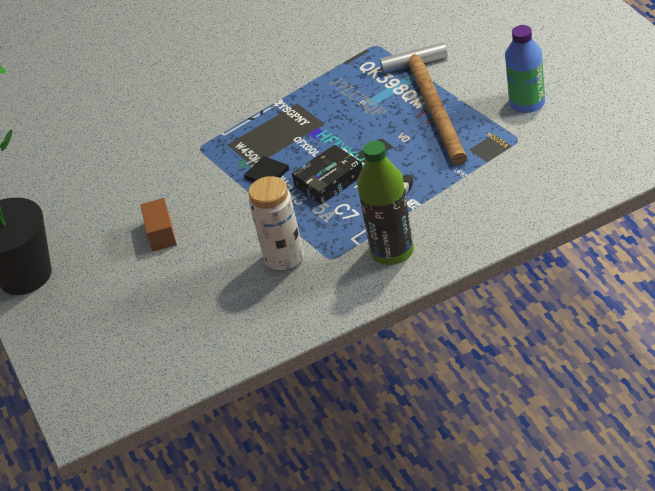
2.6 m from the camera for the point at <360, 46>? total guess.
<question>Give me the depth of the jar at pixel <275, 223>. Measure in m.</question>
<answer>approx. 2.09 m</answer>
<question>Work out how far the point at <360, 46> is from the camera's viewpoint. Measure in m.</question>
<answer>approx. 2.52 m</answer>
